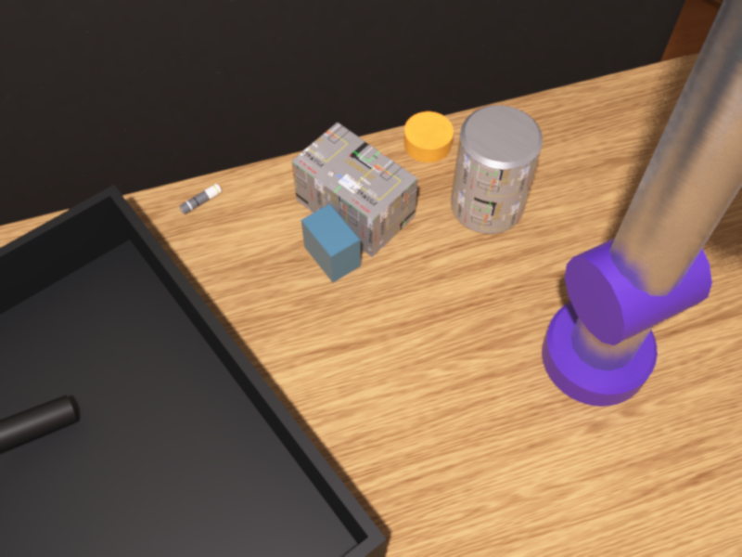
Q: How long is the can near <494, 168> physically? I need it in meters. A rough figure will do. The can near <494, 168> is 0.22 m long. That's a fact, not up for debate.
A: 0.22
